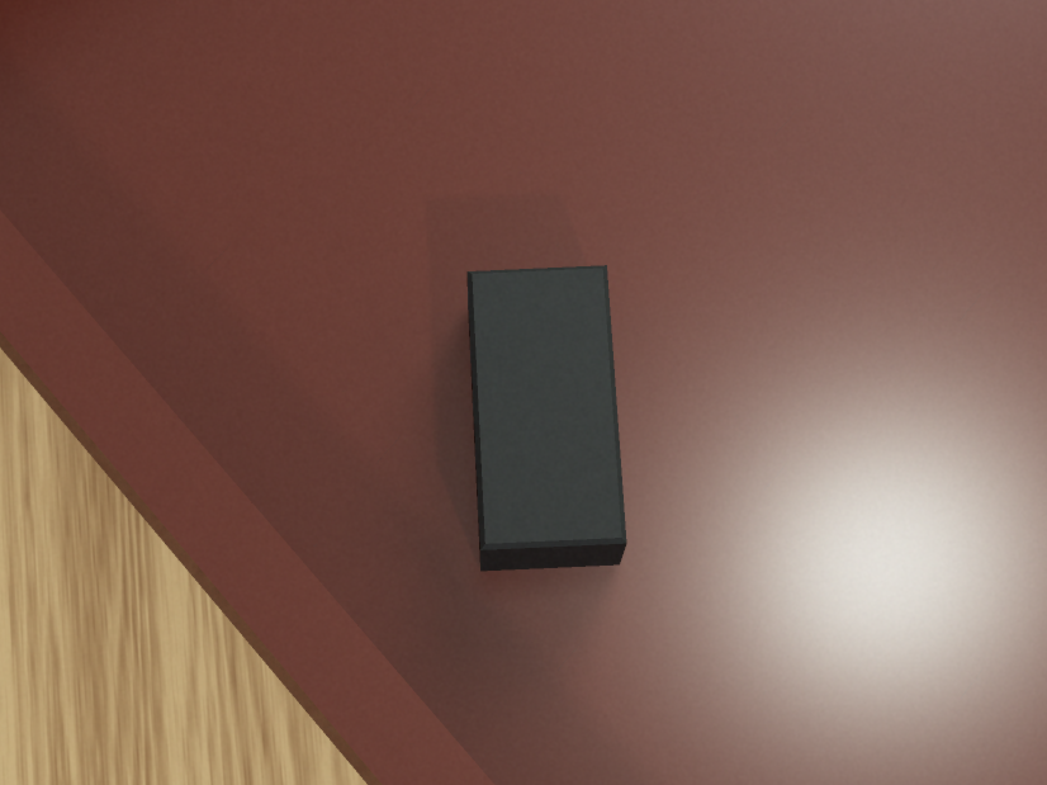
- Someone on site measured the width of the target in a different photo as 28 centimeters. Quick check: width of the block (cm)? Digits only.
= 2.7
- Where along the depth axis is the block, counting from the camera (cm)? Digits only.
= 34.5
